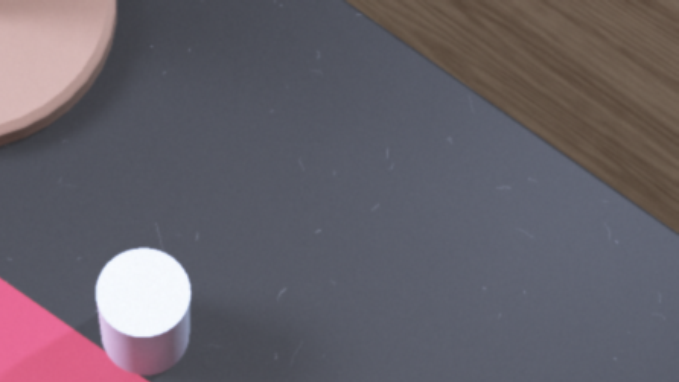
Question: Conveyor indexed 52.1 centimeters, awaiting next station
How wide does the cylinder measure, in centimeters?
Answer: 3.1

